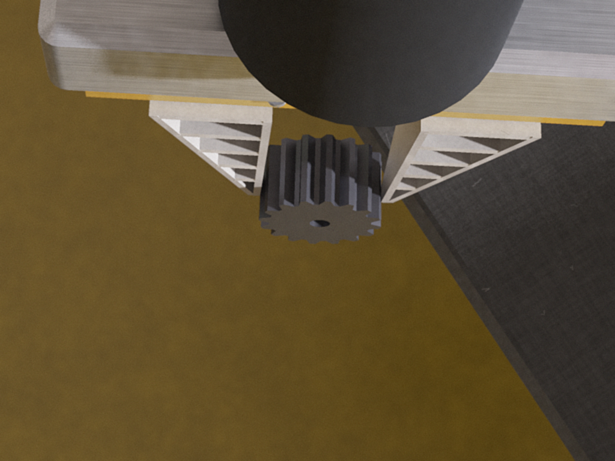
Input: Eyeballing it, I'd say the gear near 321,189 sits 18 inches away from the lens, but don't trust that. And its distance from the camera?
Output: 15.7 inches
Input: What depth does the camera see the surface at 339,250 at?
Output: 59.6 inches
